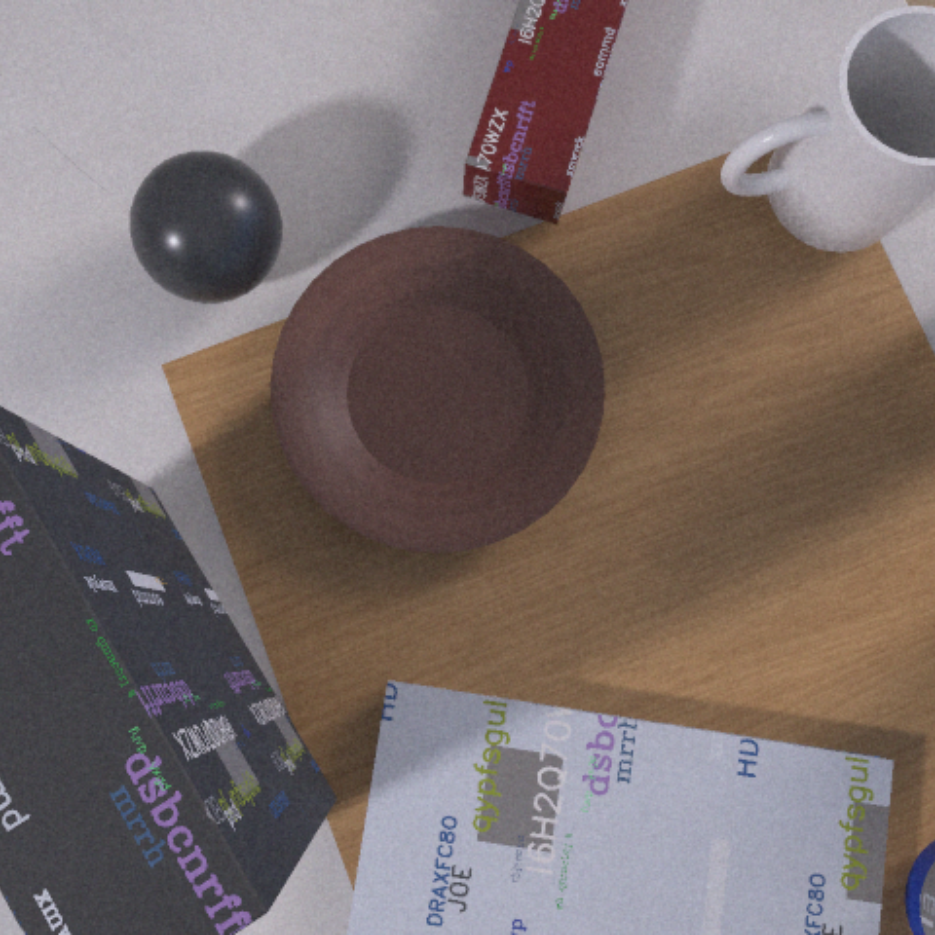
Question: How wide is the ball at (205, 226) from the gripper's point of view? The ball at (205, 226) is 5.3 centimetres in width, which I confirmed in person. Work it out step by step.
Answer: Physical span = 5.3 cm (as stated)
No estimate is needed, so the answer is 5.3 cm.
